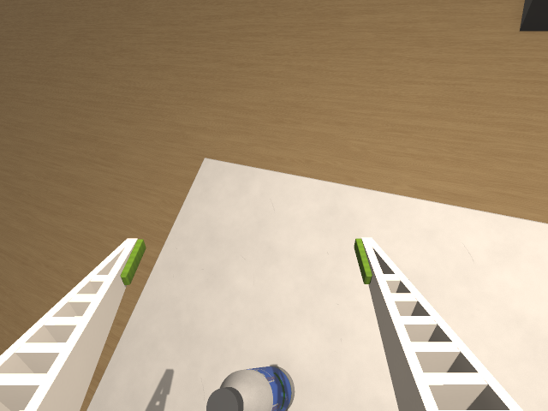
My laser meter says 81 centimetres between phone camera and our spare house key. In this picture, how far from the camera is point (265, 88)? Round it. 187 centimetres
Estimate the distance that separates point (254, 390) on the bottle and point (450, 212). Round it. 33 centimetres
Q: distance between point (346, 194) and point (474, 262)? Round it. 18 centimetres
